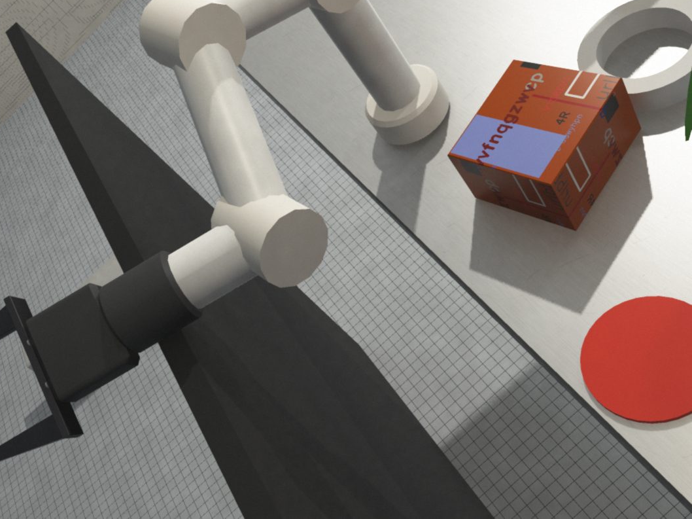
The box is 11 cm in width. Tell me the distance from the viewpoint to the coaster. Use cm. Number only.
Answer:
52.8
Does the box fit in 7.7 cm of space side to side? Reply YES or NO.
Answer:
NO
